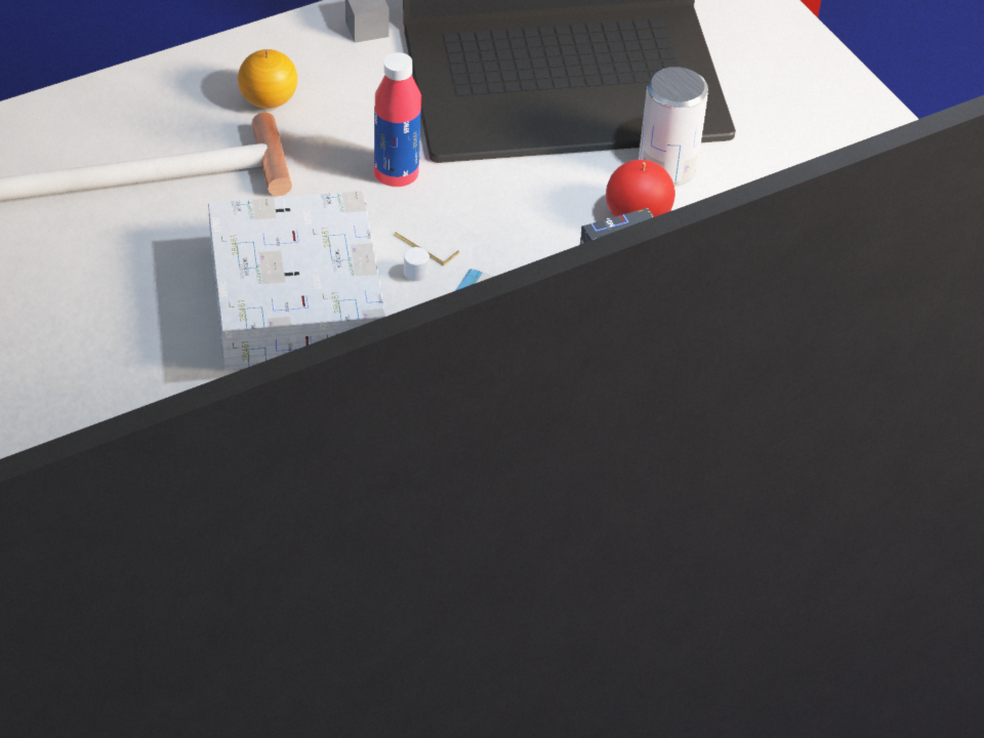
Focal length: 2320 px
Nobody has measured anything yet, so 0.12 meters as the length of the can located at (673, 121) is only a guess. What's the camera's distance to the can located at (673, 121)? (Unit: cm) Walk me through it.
Actual size: about 11.3 cm
Opposite edges: (665, 169), (680, 67)
Size in pixels = sqrt((680 - 665)^2 + (169 - 67)^2) = 103 px
Distance = focal length * actual size / size in pixels = 2320 * 11.3 / 103 = 254.5 cm
